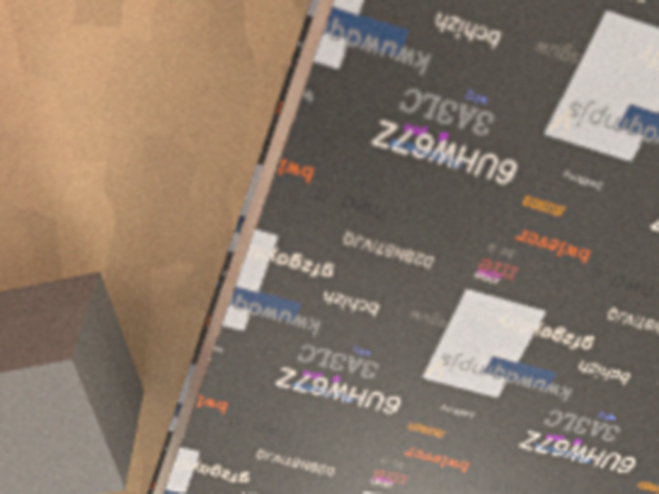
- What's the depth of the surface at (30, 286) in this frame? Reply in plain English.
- The depth at the surface at (30, 286) is 202 millimetres.
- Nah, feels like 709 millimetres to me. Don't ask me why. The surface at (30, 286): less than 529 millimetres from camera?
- Yes
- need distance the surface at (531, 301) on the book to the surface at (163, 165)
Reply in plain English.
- From the surface at (531, 301) on the book to the surface at (163, 165) it is 81 millimetres.
